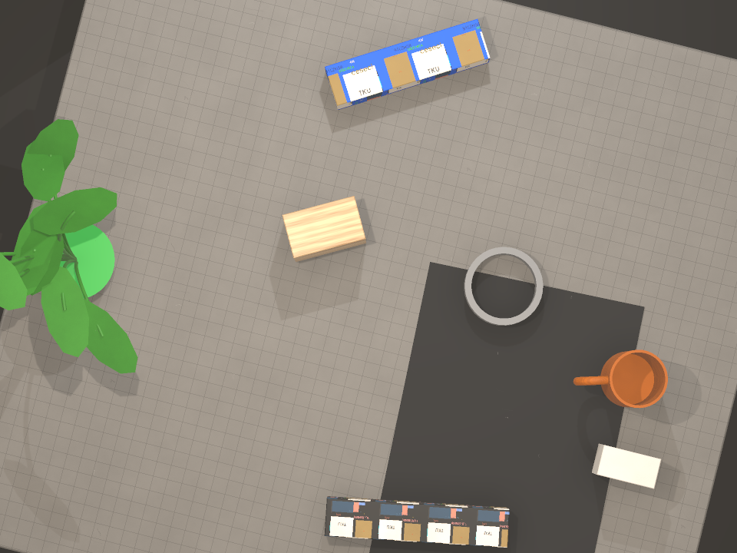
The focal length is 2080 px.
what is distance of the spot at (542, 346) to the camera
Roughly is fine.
approximately 2.4 meters
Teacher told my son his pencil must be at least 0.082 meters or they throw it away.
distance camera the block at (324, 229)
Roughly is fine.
approximately 2.4 meters
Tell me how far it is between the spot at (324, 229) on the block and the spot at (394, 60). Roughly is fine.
approximately 0.2 meters
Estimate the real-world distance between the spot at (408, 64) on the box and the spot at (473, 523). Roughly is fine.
approximately 0.5 meters
